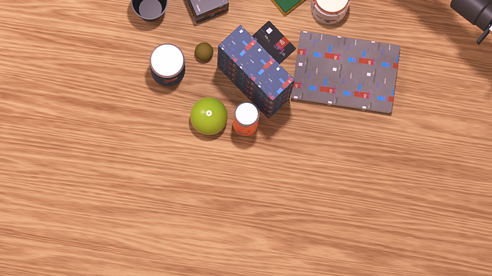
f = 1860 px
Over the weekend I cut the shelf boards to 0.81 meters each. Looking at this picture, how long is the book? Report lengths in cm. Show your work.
Distance ≈ 396.2 cm
Edge pixels: (295, 65), (395, 79)
Size in pixels = √((395 - 295)² + (79 - 65)²) = 101 px
Real size = distance · size in pixels / focal length = 396.2 · 101 / 1860 = 21.5 cm
